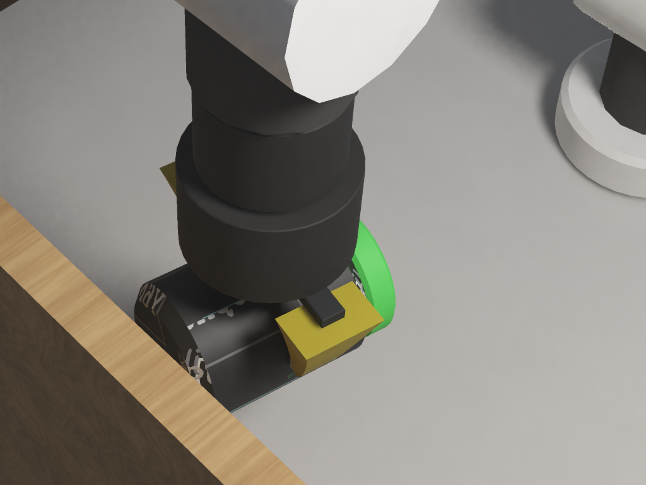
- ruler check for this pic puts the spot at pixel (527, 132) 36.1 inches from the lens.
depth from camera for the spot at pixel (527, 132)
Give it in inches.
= 36.1
